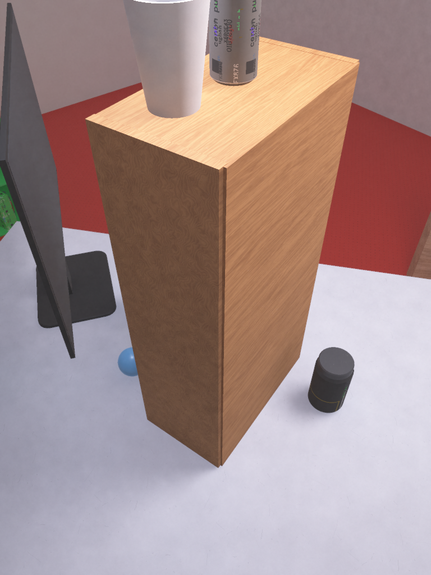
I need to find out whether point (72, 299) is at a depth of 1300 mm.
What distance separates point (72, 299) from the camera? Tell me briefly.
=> Point (72, 299) has a depth from the camera of 1090 mm.
